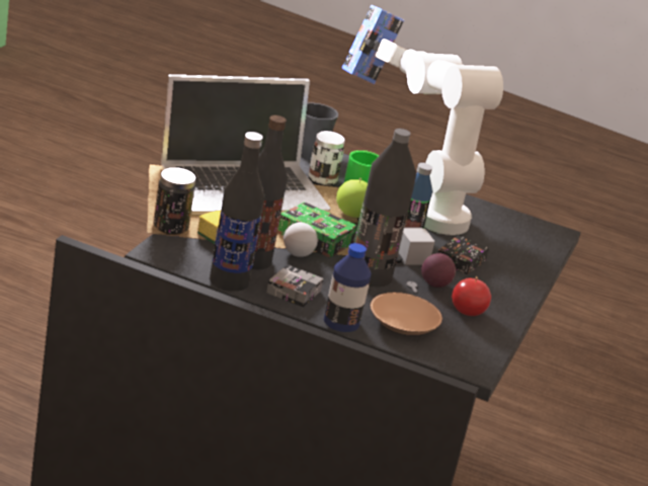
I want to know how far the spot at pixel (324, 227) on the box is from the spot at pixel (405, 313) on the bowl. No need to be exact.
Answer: About 0.3 m.
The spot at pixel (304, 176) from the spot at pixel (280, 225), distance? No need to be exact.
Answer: About 0.3 m.
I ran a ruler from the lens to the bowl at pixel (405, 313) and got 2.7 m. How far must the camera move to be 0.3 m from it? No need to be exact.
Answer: 2.4 m.
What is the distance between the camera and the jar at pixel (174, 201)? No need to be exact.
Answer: About 2.8 m.
